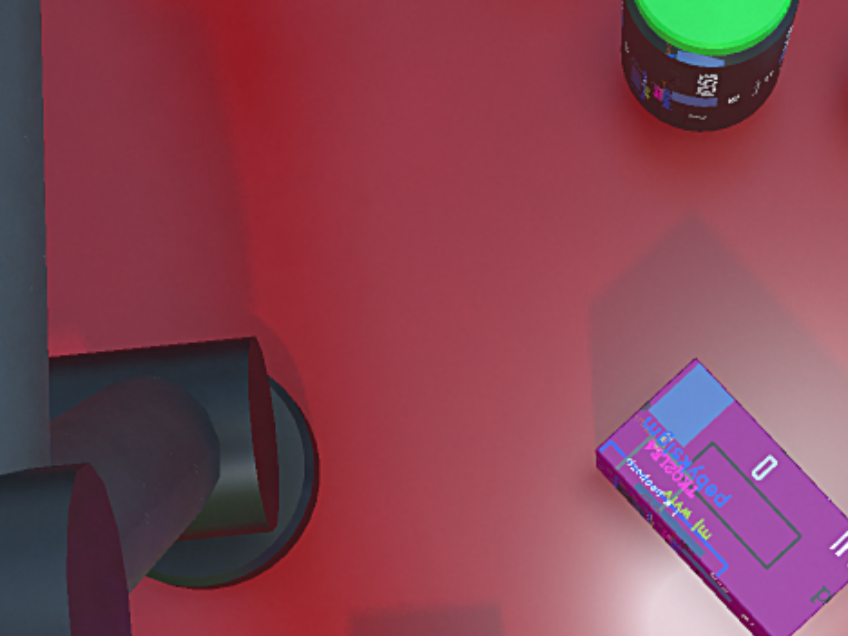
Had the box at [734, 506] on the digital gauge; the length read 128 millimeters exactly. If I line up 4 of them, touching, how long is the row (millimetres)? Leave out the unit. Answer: 512
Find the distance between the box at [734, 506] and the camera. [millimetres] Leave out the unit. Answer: 1179
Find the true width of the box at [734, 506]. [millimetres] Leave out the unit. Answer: 71
